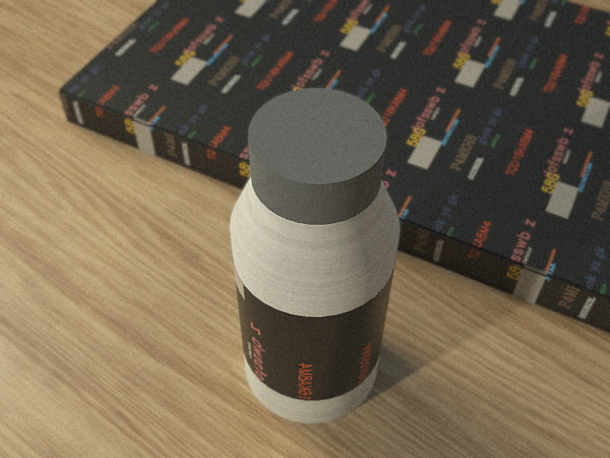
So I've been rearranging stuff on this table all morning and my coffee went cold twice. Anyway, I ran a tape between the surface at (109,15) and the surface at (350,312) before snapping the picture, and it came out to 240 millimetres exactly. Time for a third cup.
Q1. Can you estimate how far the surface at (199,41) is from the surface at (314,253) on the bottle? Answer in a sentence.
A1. The vector from the surface at (314,253) on the bottle to the surface at (199,41) has a length of 180 millimetres.

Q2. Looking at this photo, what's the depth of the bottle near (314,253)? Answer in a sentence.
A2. The depth of the bottle near (314,253) is 169 millimetres.

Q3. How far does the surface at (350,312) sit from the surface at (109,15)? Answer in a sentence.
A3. A straight line from the surface at (109,15) to the surface at (350,312) would be 240 millimetres long.

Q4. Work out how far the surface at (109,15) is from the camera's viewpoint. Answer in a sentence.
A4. The depth of the surface at (109,15) is 360 millimetres.

